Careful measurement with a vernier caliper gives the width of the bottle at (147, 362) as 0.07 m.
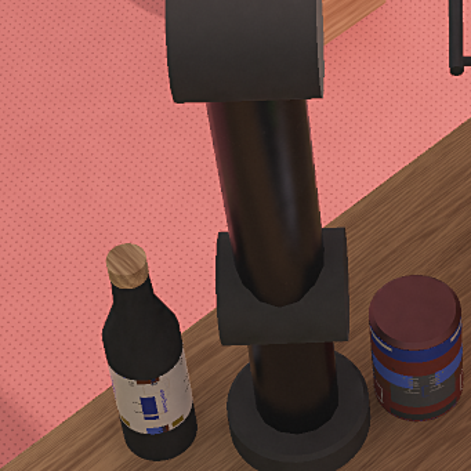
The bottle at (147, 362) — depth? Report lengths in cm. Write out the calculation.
True size: about 7.0 cm, as given
Edge pixels: (107, 359), (183, 344)
Size in pixels = sqrt((183 - 107)^2 + (359 - 344)^2) = 77 px
Focal length: about 2410 px
Depth = focal length * true size / size in pixels = 2410 * 7.0 / 77 = 219.1 cm
